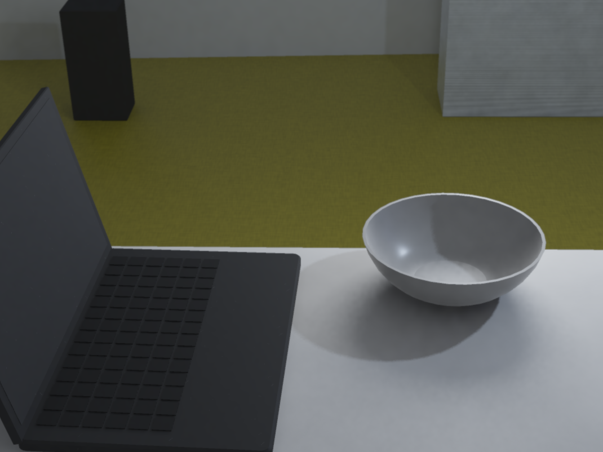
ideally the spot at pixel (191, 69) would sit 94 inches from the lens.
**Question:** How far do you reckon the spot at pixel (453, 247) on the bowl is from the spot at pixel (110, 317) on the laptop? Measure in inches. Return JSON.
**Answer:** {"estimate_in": 14.1}

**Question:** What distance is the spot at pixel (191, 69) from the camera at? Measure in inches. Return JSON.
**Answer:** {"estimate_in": 133.4}

